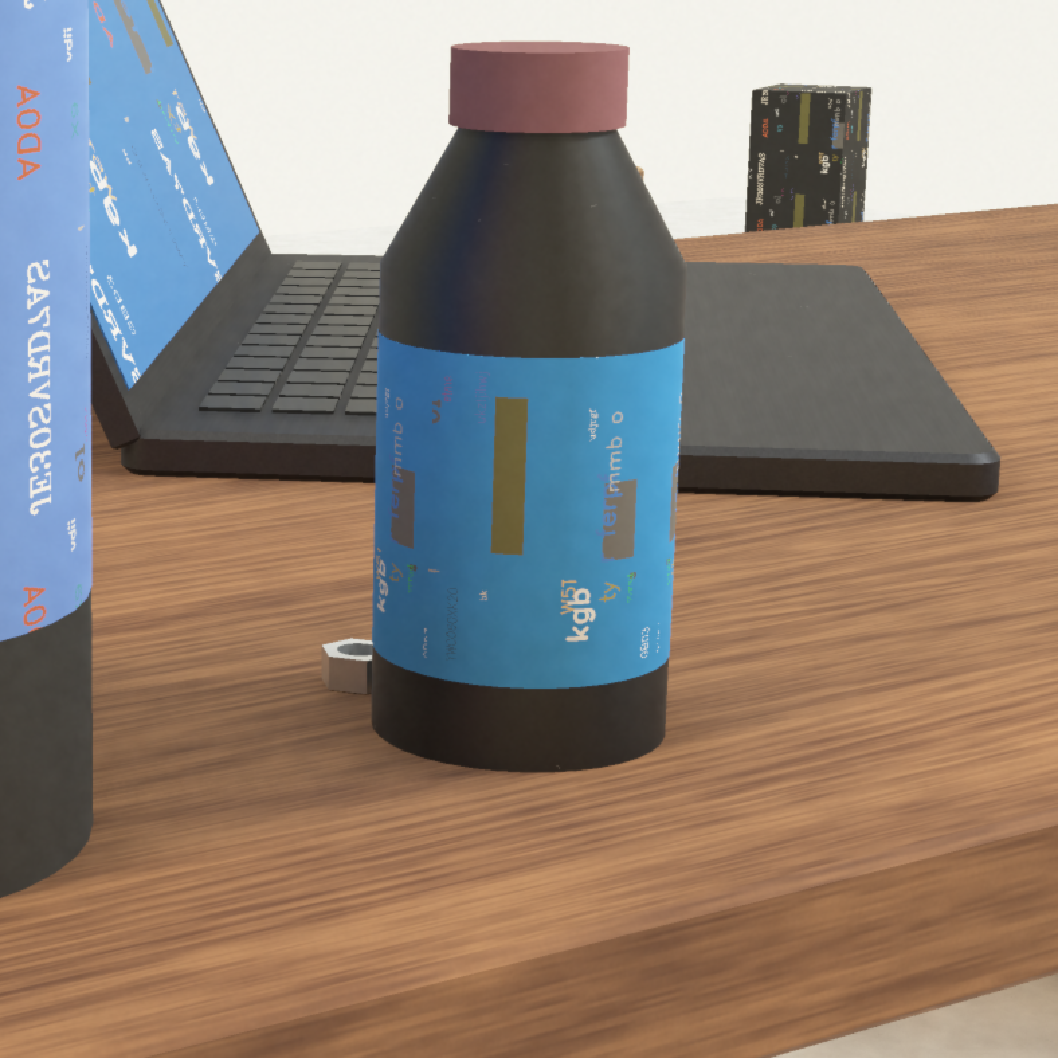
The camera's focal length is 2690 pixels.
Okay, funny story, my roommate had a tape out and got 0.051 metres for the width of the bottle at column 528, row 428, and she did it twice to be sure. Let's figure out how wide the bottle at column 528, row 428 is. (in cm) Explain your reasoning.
Real span ≈ 5.1 cm (given)
No estimate is needed, so the answer is 5.1 cm.
